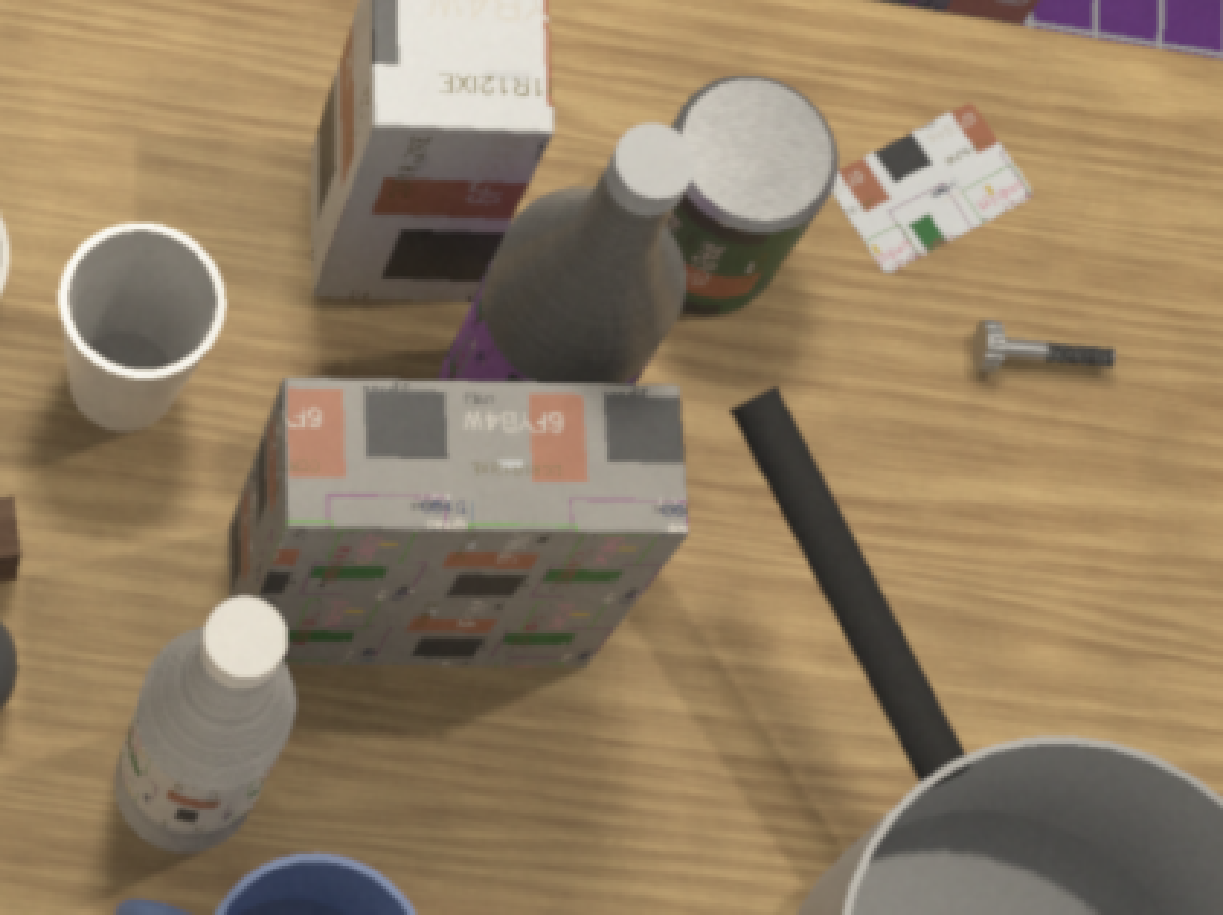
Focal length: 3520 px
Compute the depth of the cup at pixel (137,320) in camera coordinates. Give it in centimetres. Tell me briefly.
That's 155 cm.

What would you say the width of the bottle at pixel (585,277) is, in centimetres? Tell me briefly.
The bottle at pixel (585,277): about 8 cm.

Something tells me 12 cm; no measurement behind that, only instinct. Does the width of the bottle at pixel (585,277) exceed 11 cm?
No

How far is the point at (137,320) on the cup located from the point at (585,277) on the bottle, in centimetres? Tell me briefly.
Approximately 27 cm.

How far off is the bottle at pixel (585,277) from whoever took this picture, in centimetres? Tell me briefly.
That's 135 cm.

